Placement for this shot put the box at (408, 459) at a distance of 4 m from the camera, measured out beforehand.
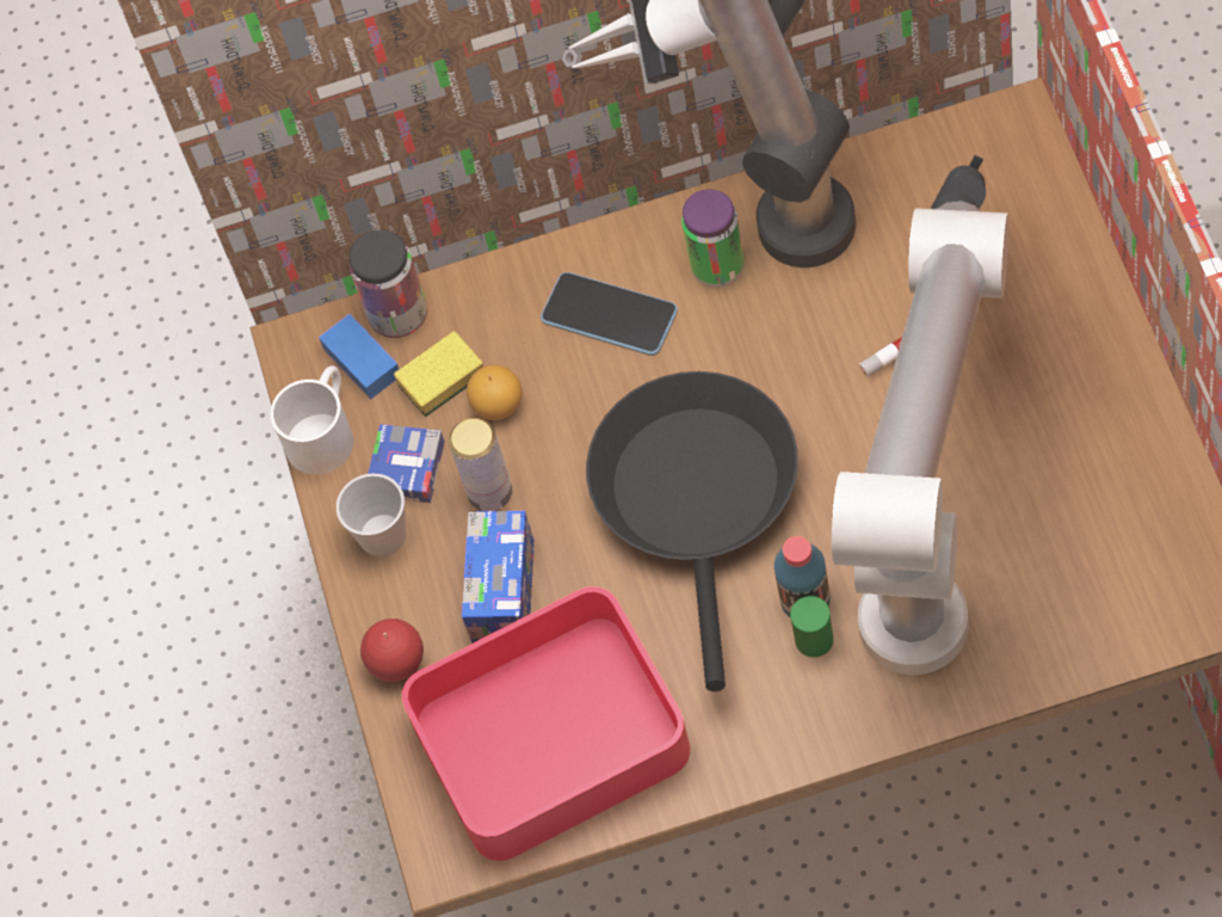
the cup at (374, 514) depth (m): 3.99
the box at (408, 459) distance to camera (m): 4
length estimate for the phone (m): 0.16
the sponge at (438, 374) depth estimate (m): 4.05
